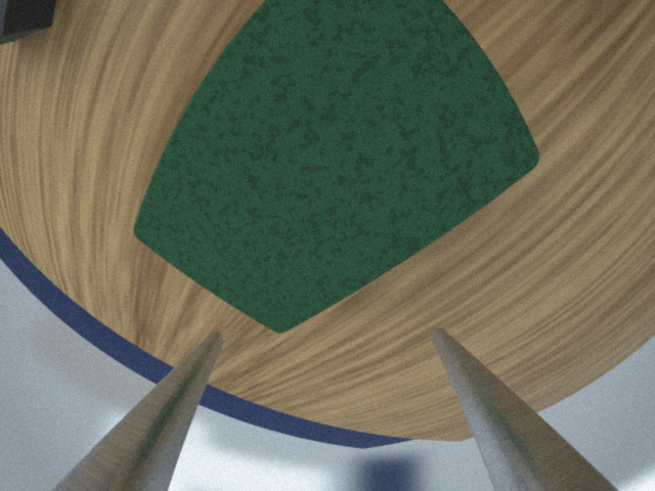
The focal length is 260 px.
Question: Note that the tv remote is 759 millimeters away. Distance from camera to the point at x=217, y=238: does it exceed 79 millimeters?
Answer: No.

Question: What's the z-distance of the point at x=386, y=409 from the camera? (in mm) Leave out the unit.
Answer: 235

